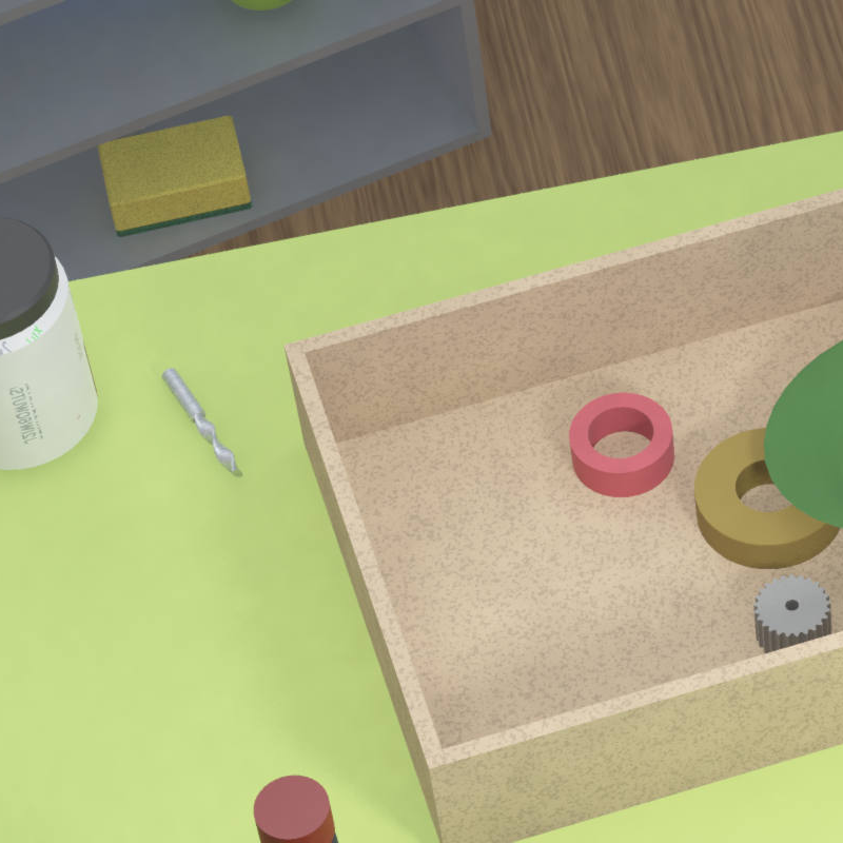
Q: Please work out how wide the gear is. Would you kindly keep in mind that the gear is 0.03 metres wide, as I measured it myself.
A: 0.03 metres
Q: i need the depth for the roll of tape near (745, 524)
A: 1.59 metres
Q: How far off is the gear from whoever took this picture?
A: 1.55 metres
